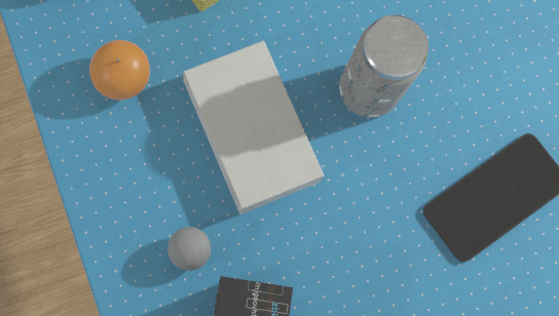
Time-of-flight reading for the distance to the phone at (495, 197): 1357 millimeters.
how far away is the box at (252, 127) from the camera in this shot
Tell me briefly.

1313 millimeters.

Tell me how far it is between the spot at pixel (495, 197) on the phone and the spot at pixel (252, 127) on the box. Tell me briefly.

326 millimeters

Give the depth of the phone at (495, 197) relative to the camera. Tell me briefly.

1357 millimeters.

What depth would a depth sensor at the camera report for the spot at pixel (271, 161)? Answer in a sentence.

It's 1306 millimeters away.

